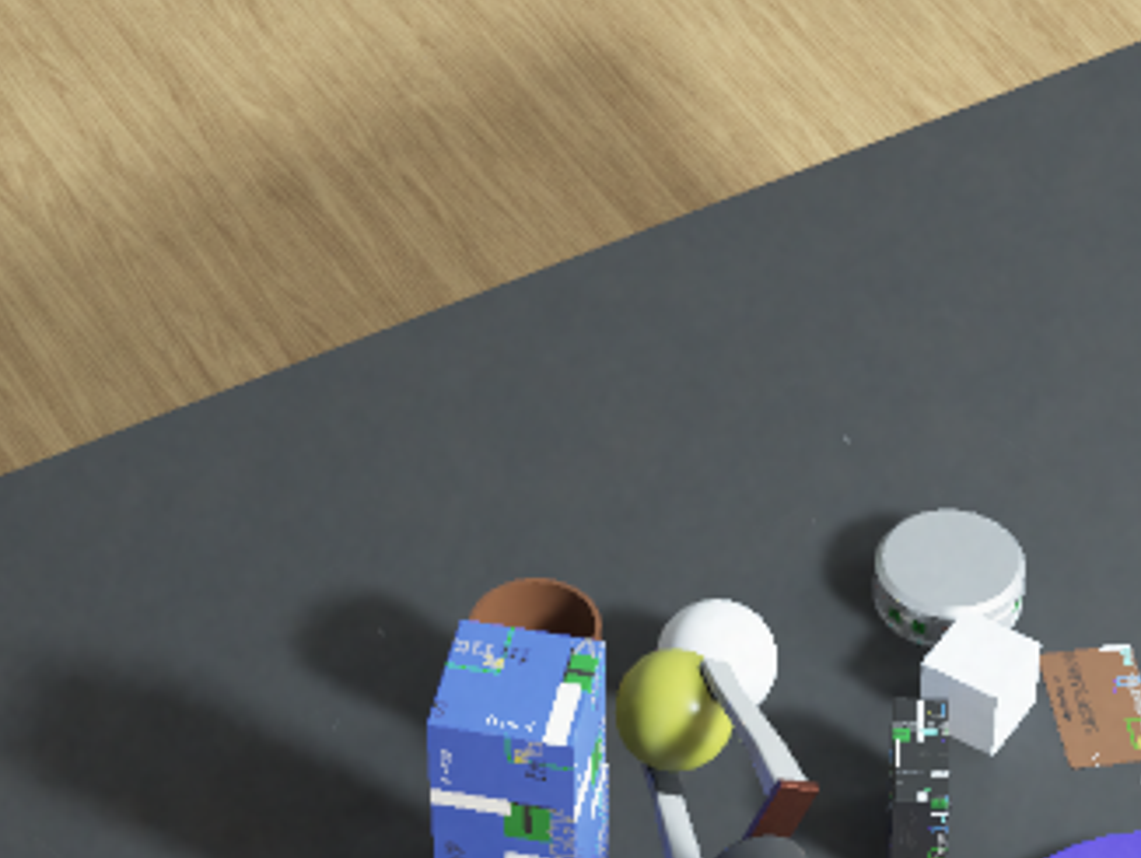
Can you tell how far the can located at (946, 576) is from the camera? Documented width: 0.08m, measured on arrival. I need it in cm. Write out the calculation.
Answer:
Actual size = 8.0 cm (your figure)
Endpoints: (876, 579), (1023, 579)
Size in the image = 1023 − 876 = 147 px
Focal length ≈ 4210 px
Depth = focal length × actual size ÷ size in the image = 4210 × 8.0 ÷ 147 = 229.1 cm
